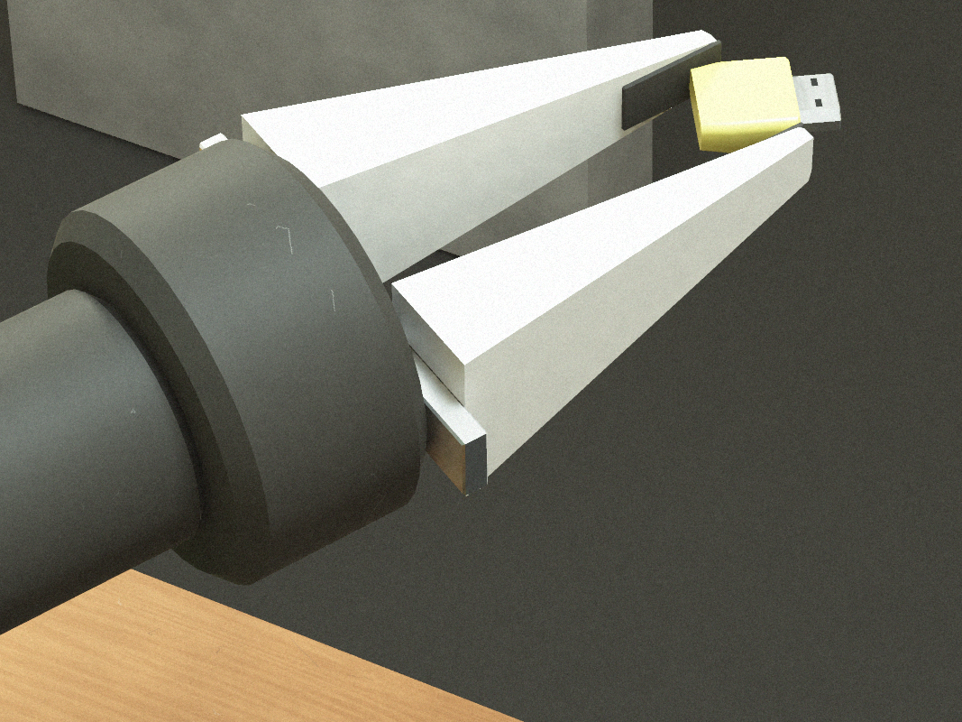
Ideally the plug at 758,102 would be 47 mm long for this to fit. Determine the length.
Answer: 31 mm.
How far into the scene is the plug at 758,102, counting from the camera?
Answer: 1023 mm.
